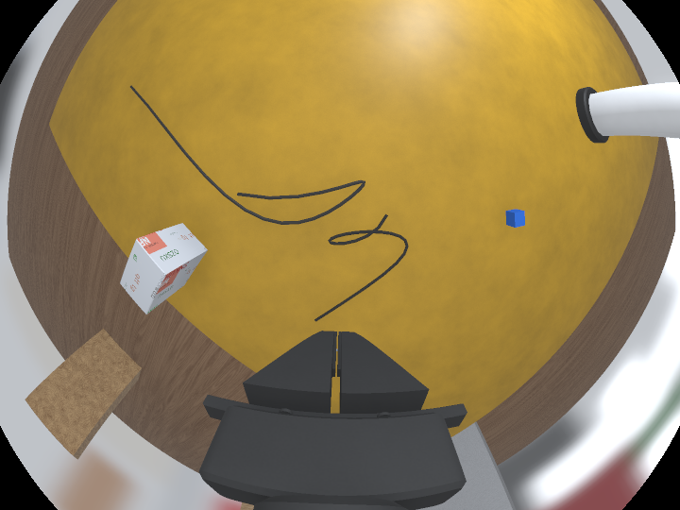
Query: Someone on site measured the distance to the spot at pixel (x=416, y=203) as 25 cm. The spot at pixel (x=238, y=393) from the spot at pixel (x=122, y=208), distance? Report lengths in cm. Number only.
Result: 190
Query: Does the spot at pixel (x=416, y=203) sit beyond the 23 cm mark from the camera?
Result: Yes.
